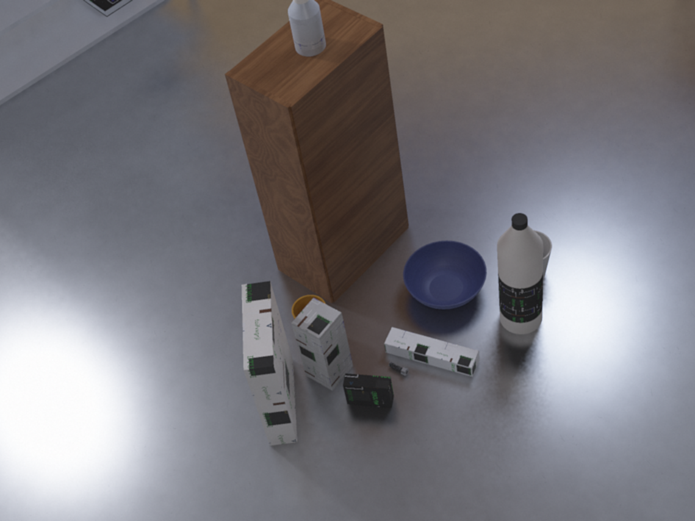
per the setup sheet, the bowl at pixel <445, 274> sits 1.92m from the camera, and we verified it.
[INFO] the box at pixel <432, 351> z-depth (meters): 1.8
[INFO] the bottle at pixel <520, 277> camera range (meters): 1.72
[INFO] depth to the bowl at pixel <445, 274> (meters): 1.92
